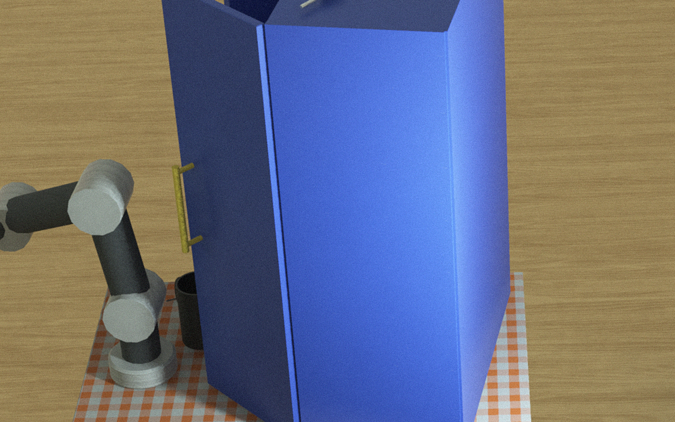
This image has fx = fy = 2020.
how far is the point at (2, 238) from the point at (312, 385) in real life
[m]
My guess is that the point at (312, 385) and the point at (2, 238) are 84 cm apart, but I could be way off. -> 0.65m
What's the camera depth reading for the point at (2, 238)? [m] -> 3.3m
